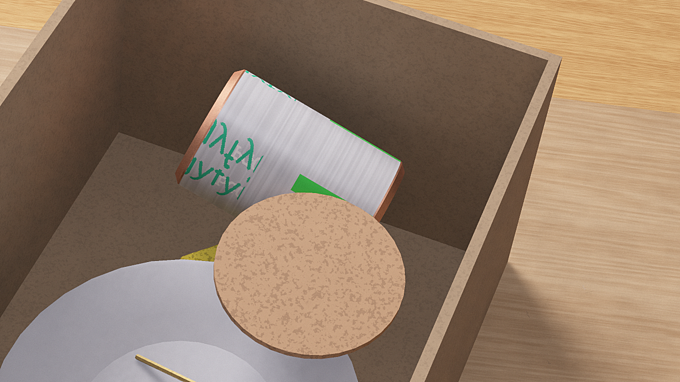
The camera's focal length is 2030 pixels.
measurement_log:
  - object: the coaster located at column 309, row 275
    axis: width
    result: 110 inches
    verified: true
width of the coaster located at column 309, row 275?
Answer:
It looks closer to 4 inches, so I'd double-check that 110 inches.
